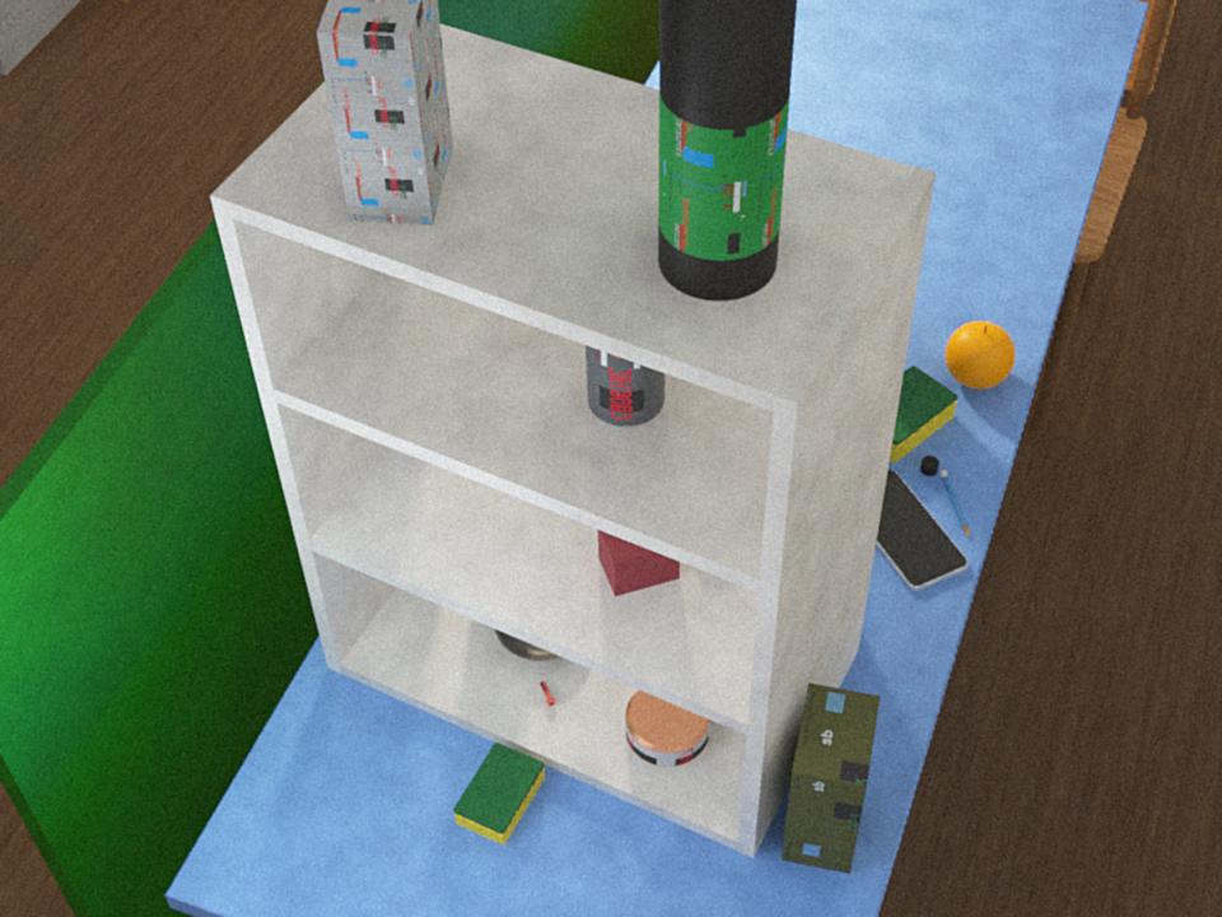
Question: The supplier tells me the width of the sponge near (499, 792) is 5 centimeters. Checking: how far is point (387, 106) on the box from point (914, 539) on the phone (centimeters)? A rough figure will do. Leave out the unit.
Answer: 75

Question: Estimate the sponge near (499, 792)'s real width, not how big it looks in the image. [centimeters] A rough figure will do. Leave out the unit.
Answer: 5

